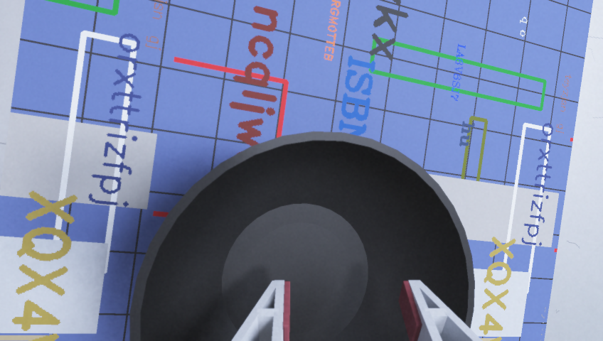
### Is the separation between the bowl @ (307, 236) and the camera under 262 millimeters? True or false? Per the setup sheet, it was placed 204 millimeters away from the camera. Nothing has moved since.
true

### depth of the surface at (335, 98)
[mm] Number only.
210

